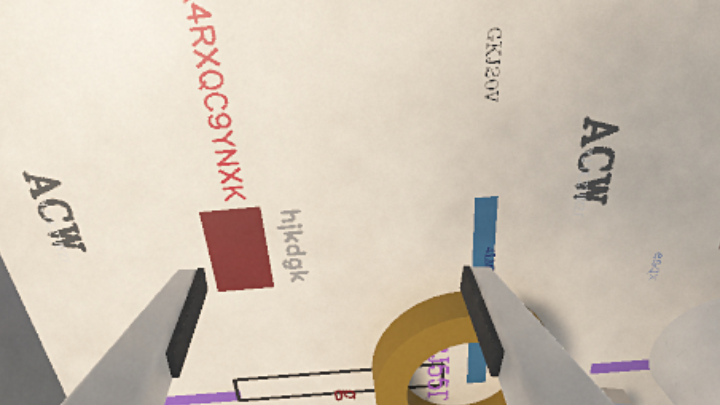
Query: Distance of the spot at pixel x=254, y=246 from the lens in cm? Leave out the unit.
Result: 28.1
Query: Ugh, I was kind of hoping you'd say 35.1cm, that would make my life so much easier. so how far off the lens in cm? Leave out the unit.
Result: 28.1
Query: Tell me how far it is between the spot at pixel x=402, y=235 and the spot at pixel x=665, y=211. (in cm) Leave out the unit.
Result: 14.4
